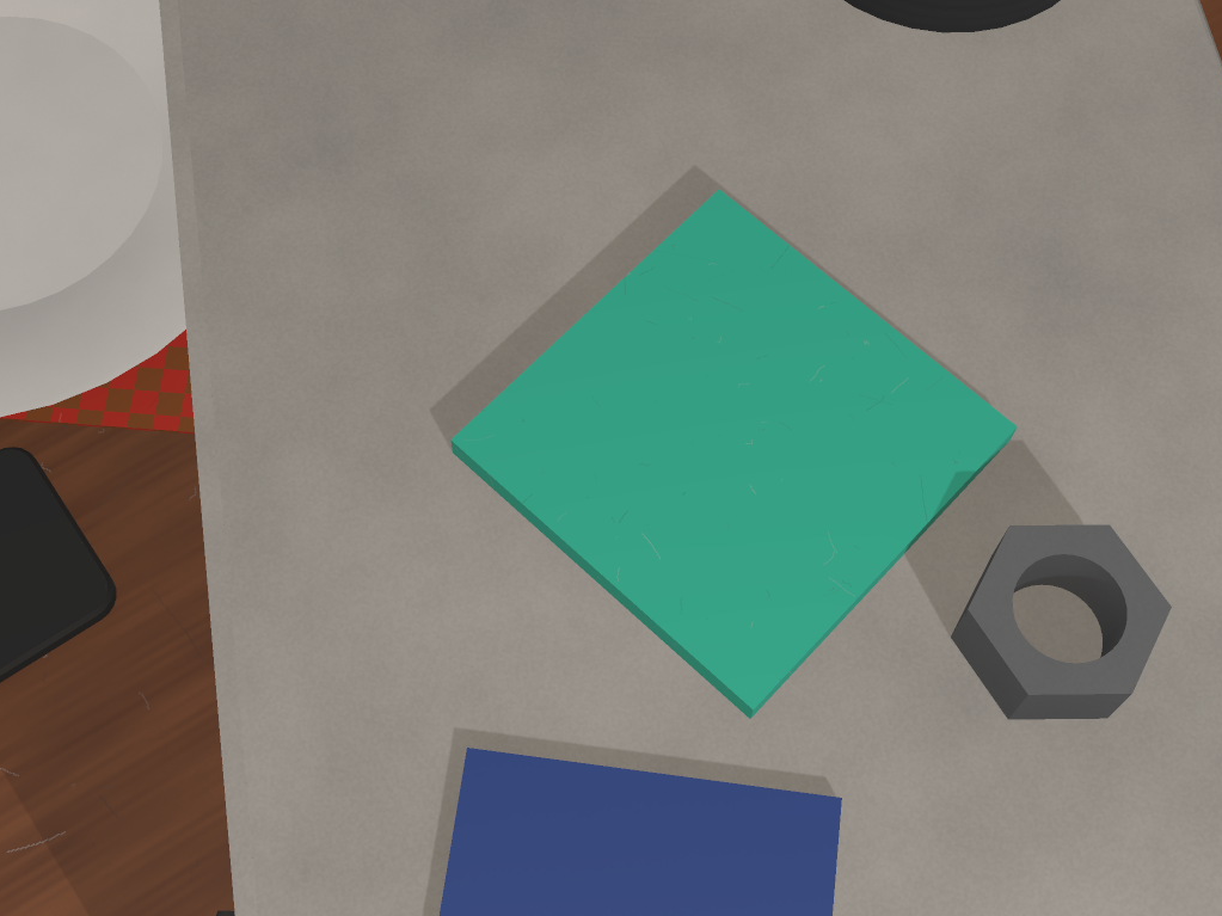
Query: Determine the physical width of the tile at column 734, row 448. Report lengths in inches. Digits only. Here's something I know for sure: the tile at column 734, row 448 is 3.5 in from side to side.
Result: 3.5
